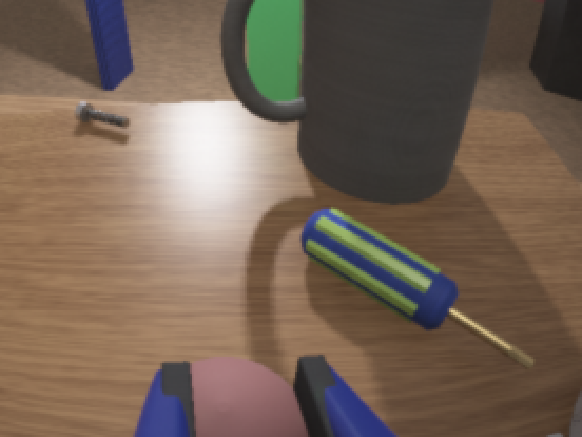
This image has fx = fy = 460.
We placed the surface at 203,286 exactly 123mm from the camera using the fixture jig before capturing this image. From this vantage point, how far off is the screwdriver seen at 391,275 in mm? 114mm
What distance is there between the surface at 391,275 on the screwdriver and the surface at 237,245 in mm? 46mm
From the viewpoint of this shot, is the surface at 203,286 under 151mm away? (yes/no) yes
